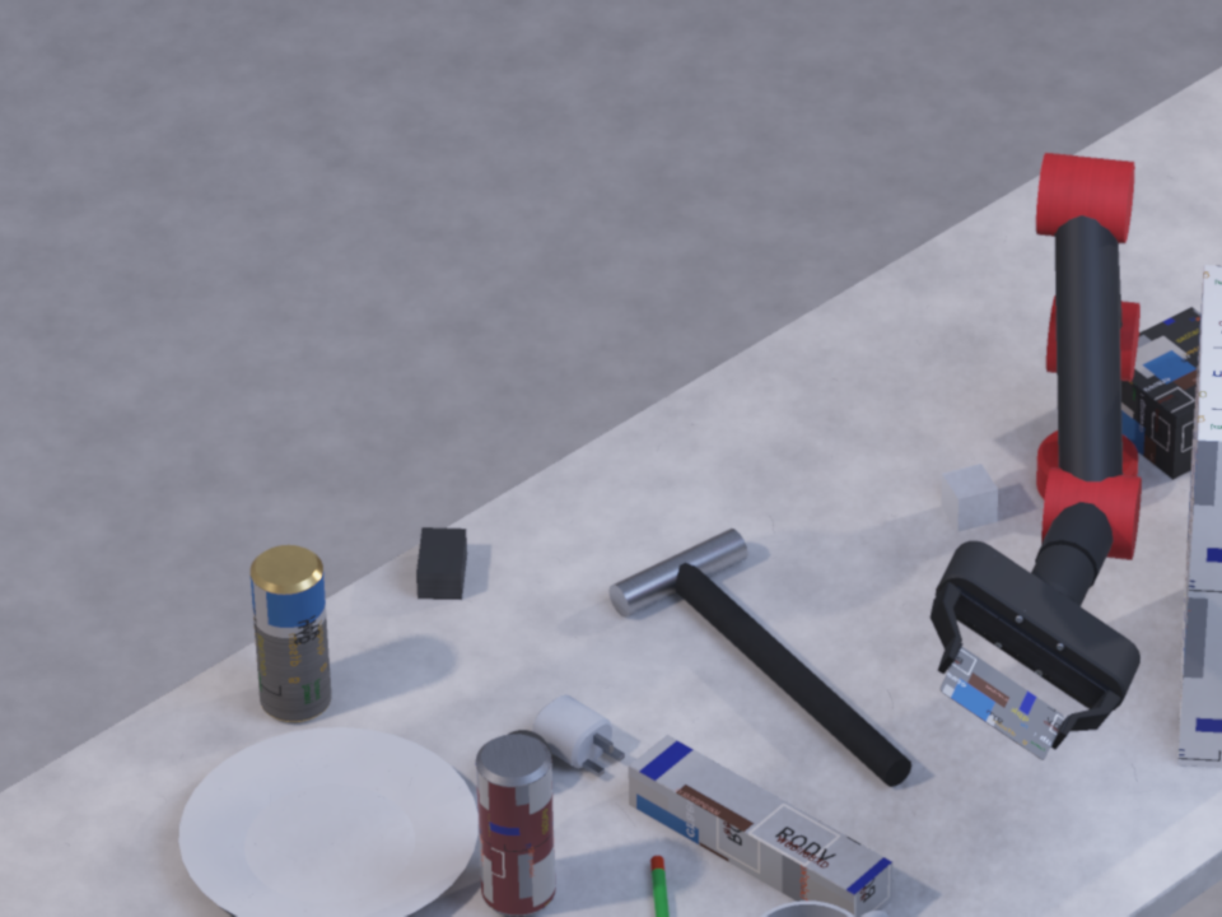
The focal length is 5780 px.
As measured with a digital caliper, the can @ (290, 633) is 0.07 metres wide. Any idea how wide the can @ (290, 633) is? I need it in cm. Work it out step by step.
Real size = 7.0 cm (given)
So the width is 7.0 cm.
